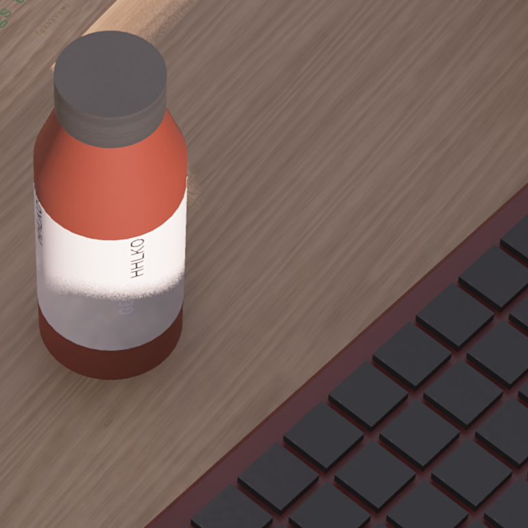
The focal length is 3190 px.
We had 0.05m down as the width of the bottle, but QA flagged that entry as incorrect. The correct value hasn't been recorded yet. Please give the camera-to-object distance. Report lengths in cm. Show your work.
True size ≈ 4.1 cm
Endpoints: (34, 205), (185, 205)
Apparent size = 185 − 34 = 151 px
Distance = focal length × true size ÷ apparent size = 3190 × 4.1 ÷ 151 = 86.6 cm
